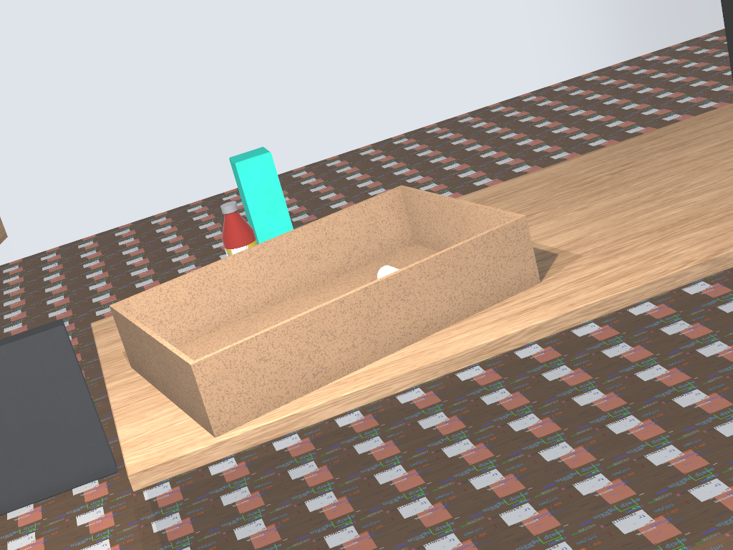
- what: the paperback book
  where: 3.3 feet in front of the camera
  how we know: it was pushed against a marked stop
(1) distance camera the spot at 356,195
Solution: It's about 18.9 feet away.
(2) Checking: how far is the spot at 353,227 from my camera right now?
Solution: 7.2 feet, roughly.
